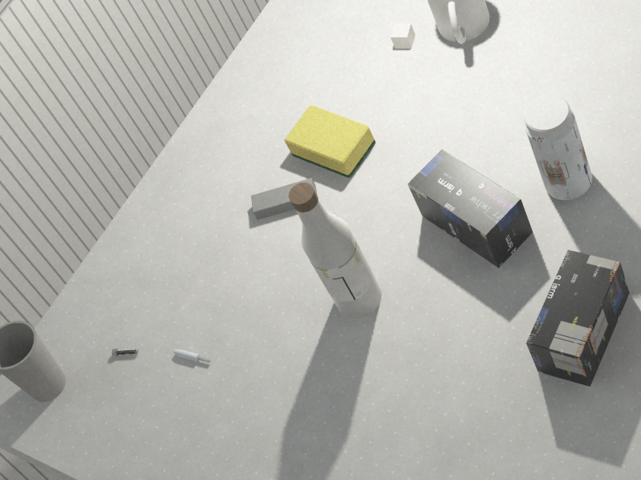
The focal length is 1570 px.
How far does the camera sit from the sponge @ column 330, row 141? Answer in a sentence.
The sponge @ column 330, row 141 sits about 2.1 m away.
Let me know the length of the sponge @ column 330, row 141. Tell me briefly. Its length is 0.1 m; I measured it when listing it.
According to the information above, 0.1 m.
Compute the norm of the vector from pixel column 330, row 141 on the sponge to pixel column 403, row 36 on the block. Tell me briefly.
Straight line: 0.2 m.
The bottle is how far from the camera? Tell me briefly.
1.7 m.
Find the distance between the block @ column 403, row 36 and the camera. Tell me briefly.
2 m.
